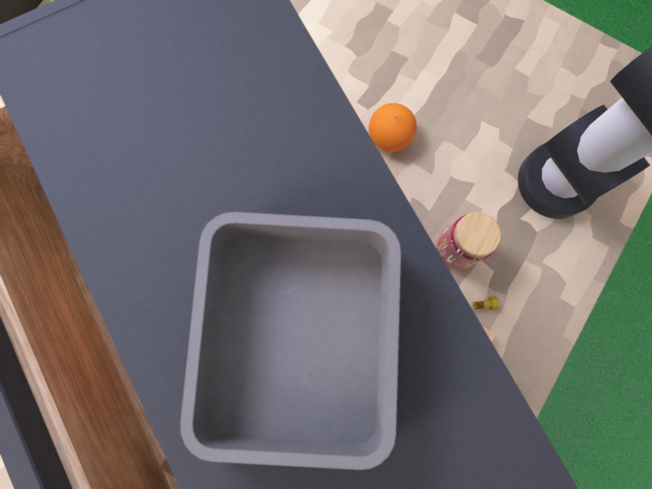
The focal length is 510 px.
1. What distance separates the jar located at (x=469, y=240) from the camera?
689 mm
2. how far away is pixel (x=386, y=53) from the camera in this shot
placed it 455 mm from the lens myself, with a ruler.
455 mm
